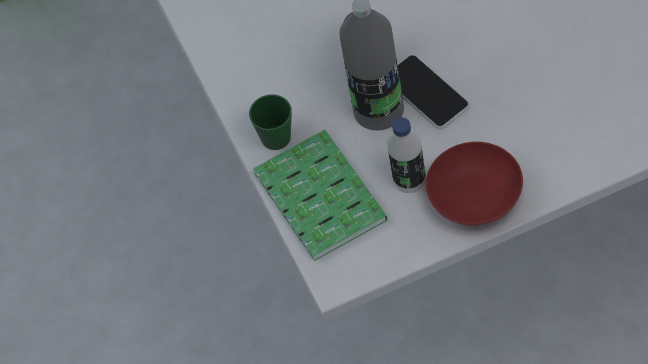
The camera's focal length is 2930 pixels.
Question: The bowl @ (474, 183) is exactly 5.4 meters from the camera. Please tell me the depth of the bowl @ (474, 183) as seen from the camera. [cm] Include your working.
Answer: Distance from the camera: about 540.0 cm (as stated)
Answer: 540.0 cm
